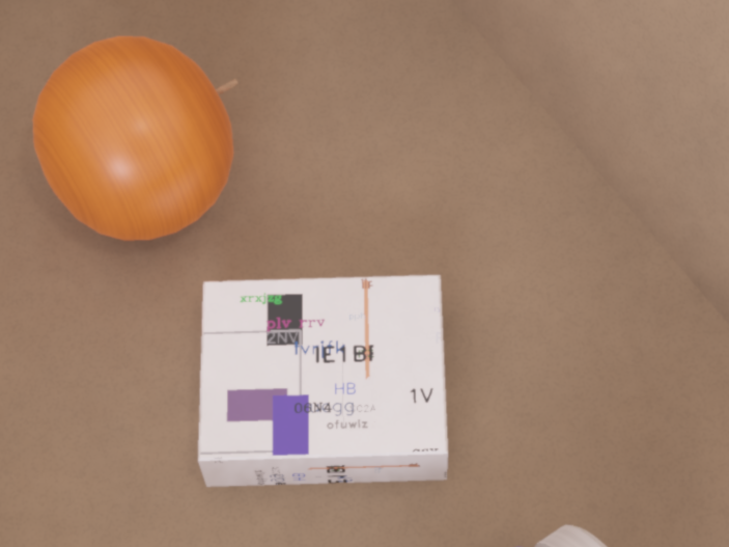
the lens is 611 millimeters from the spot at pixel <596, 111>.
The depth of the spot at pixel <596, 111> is 611 millimeters.
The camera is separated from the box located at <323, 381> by 574 millimeters.
